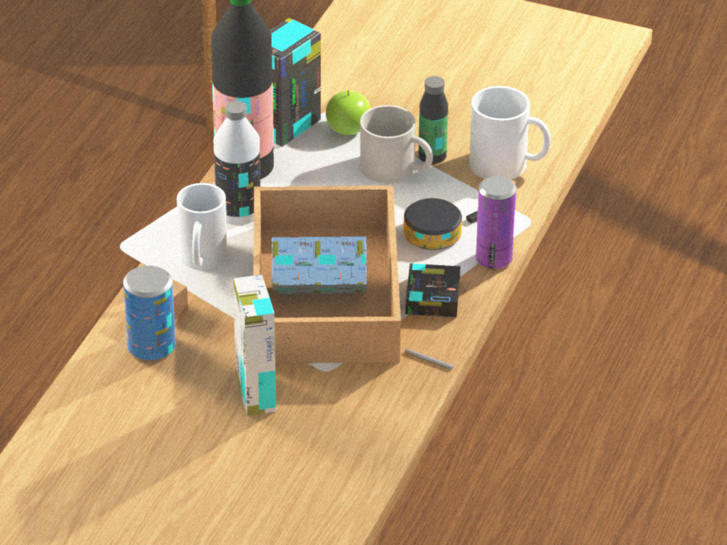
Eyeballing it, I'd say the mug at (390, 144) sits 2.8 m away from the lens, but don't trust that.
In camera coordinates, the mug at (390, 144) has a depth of 3.92 m.
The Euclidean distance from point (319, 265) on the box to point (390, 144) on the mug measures 0.3 m.
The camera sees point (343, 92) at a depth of 4.03 m.
